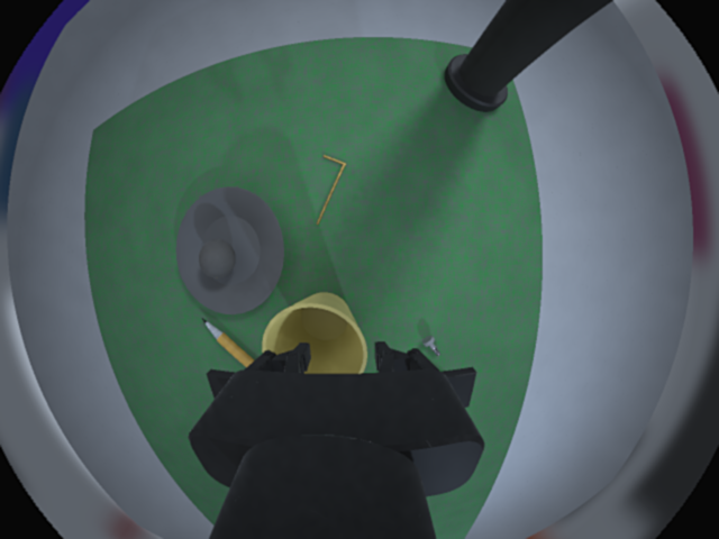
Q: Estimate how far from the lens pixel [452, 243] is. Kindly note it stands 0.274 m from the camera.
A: 0.274 m
